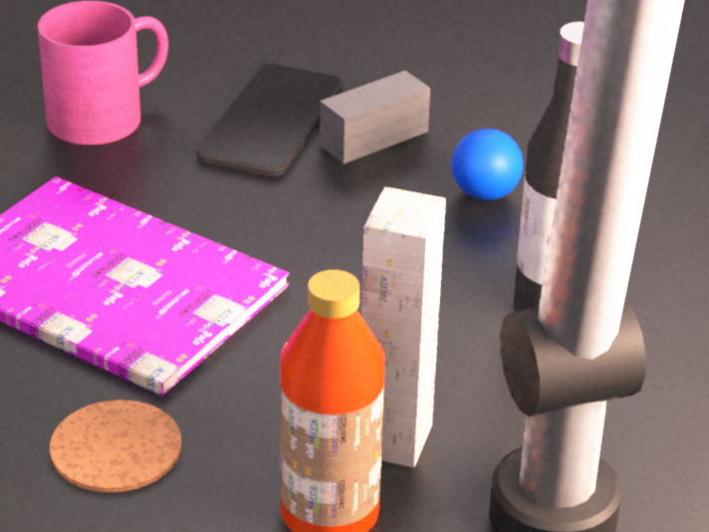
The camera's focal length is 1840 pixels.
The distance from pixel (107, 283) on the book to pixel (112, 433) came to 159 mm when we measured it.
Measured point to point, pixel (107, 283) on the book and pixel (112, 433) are 159 mm apart.
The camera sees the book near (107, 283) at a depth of 1362 mm.
